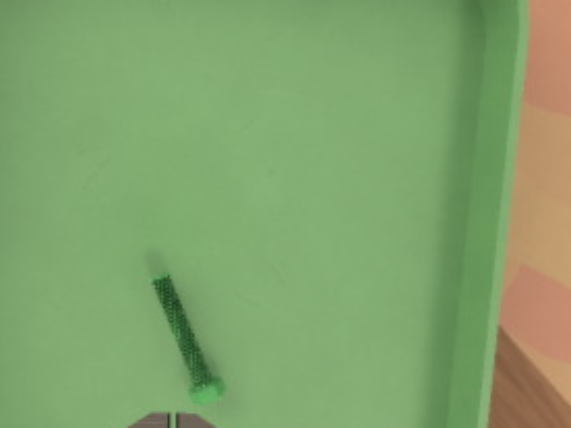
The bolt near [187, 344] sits 11 inches from the camera.
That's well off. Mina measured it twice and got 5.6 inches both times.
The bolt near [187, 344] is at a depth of 5.6 inches.
